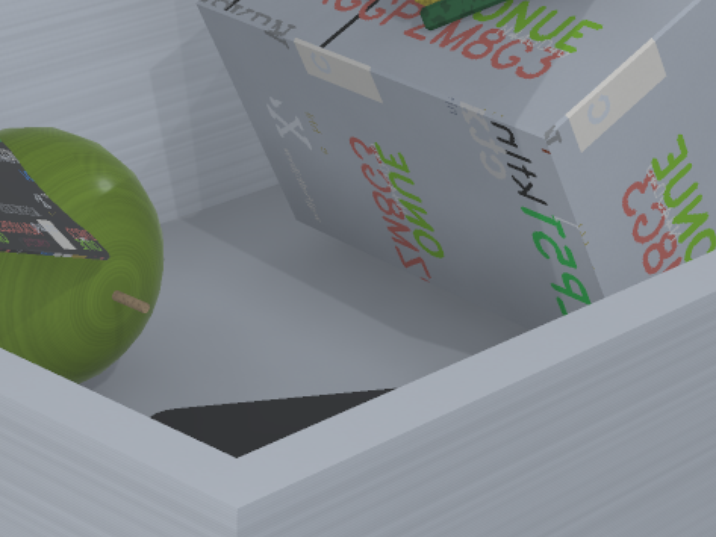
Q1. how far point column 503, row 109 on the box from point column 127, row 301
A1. roughly 0.098 m

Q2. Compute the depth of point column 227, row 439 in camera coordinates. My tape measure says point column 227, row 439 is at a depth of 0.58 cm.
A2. It looks closer to 0.582 m, so I'd double-check that 0.58 cm.

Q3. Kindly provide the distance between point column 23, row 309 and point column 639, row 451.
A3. roughly 0.229 m

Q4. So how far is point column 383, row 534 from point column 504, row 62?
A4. roughly 0.27 m

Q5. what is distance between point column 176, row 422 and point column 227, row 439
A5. roughly 0.014 m

